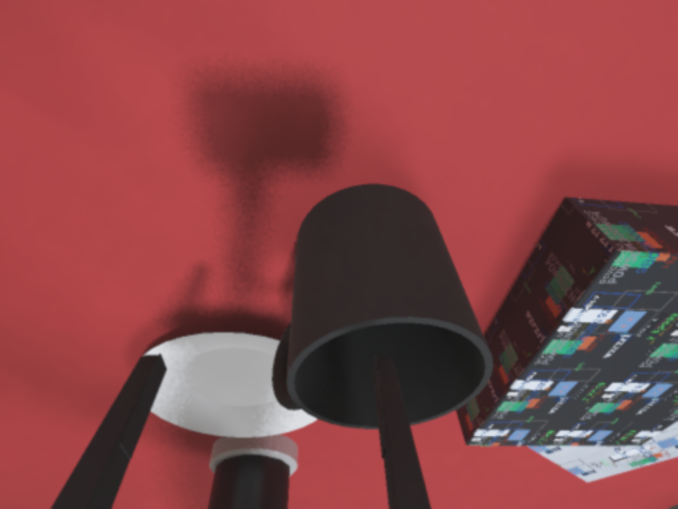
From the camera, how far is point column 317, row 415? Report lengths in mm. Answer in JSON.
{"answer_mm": 168}

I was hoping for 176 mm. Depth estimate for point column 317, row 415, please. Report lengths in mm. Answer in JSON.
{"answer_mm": 168}

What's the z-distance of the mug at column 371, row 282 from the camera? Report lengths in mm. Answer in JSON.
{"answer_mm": 139}

